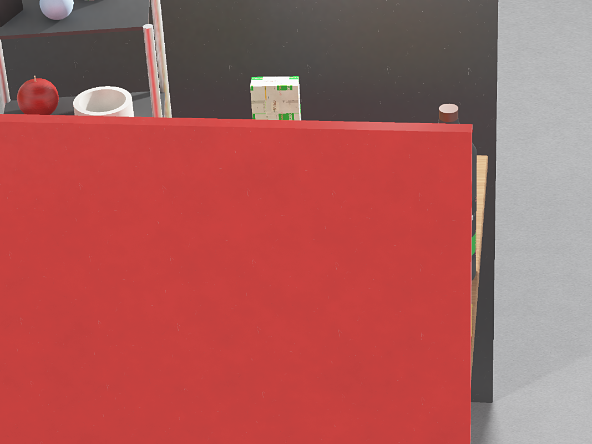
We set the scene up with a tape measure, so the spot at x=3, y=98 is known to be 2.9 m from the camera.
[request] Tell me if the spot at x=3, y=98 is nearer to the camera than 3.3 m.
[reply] Yes
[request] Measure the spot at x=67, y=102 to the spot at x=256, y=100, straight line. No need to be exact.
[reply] Approximately 0.4 m
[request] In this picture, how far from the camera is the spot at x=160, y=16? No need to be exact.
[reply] Approximately 2.8 m
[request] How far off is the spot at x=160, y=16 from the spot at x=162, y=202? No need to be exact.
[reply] Approximately 0.6 m
